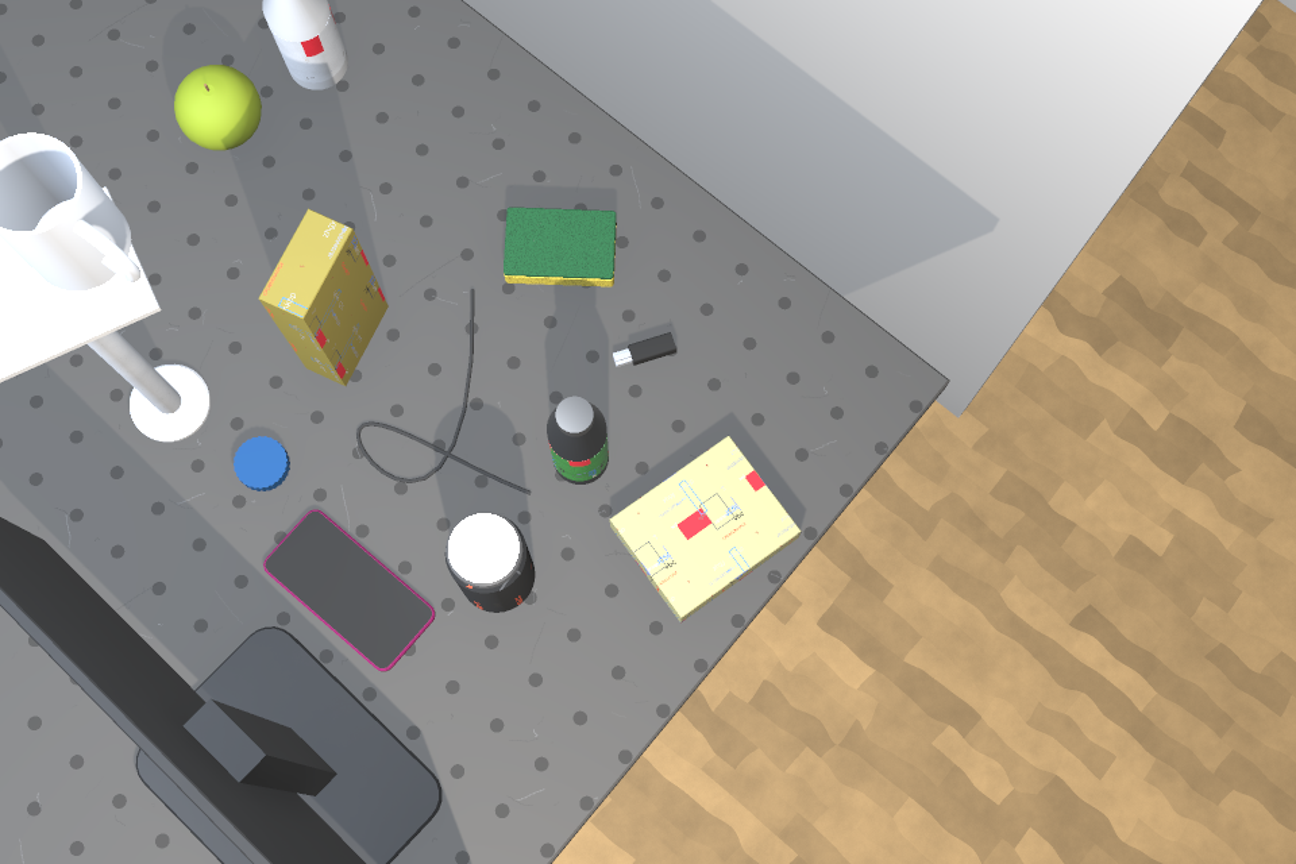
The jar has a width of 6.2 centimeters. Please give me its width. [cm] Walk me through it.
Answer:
Physical size = 6.2 cm (your figure)
So the width is 6.2 cm.
